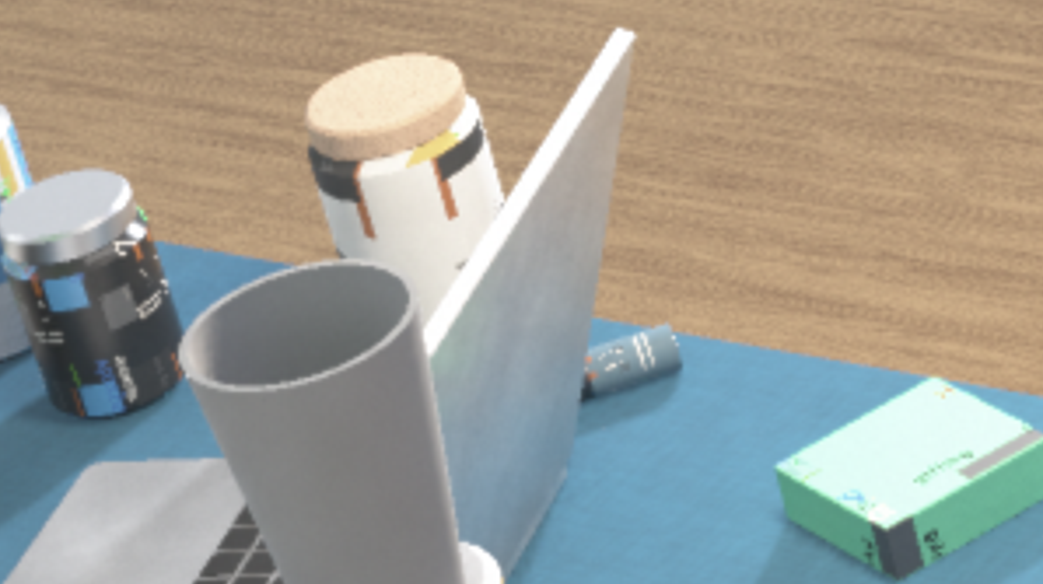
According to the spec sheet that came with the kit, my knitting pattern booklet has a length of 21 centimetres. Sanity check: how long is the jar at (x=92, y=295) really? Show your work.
Depth ~ 228.4 cm
Edge pixels: (53, 176), (131, 412)
Apparent span = sqrt((131 - 53)**2 + (412 - 176)**2) = 249 px
Focal length ~ 5000 px
Actual span = depth * apparent span / focal length = 228.4 * 249 / 5000 = 11.4 cm
